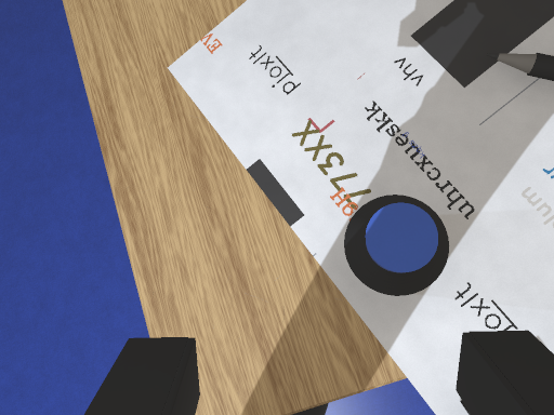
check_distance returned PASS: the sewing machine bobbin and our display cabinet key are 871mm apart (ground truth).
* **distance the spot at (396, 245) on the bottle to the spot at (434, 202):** 142mm
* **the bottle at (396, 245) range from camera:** 176mm
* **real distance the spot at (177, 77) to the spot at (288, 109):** 106mm
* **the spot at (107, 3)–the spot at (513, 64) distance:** 359mm
